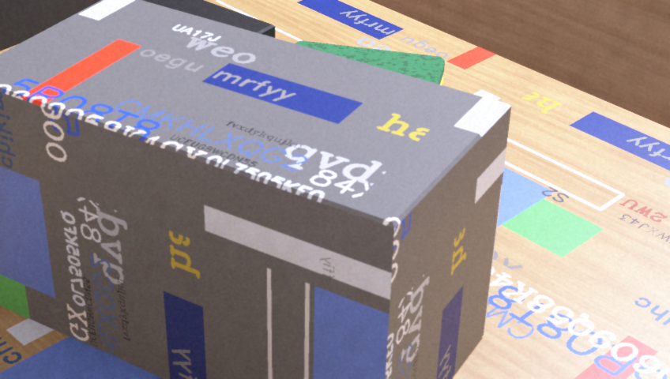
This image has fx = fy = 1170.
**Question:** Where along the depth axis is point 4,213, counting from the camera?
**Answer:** ~324 mm

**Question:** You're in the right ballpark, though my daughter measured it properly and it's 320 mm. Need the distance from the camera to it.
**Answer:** 320 mm

